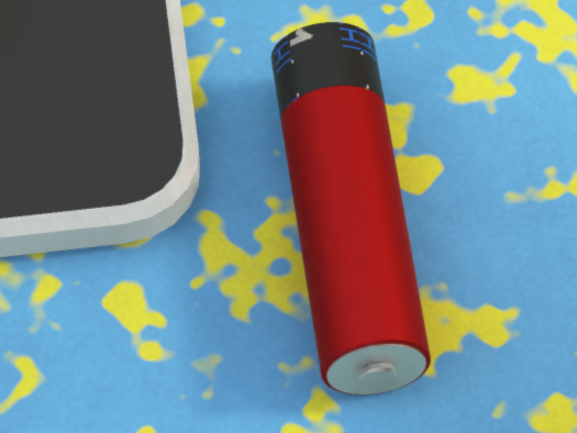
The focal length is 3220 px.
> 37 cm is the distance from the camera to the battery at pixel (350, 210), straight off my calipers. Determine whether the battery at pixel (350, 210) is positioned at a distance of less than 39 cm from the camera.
yes
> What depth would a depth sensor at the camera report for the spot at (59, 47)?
approx. 39 cm
